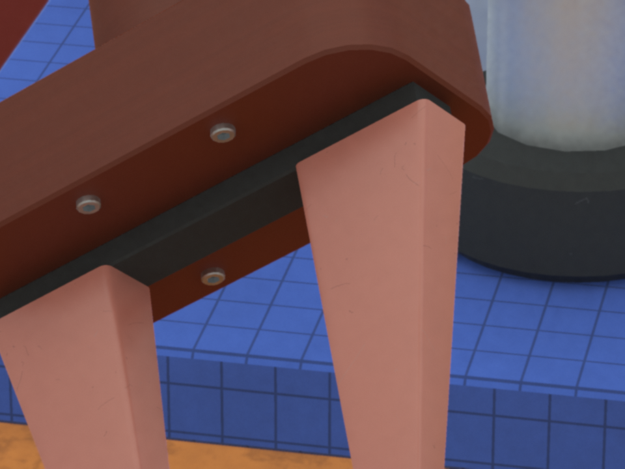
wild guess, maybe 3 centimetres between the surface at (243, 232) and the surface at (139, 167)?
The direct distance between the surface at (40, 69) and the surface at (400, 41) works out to 50.9 centimetres.
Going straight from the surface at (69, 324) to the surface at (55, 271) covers 1.4 centimetres.
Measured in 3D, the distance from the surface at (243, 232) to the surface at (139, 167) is 2.8 centimetres.
